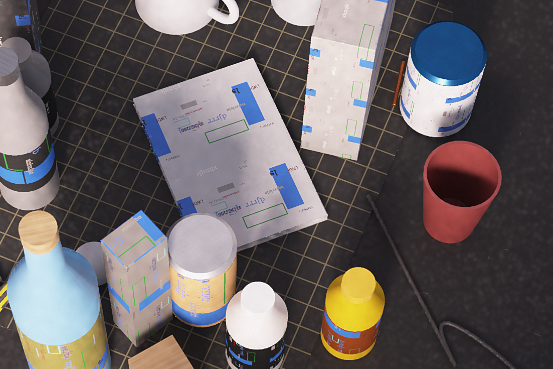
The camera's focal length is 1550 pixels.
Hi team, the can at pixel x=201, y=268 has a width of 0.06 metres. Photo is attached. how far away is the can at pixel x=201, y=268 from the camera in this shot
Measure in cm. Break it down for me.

Actual span ≈ 6.0 cm (from the question)
Edges: (169, 272), (236, 266)
Span in the image = sqrt((236 - 169)^2 + (272 - 266)^2) = 67 px
Depth = focal length * actual span / span in the image = 1550 * 6.0 / 67 = 138.8 cm
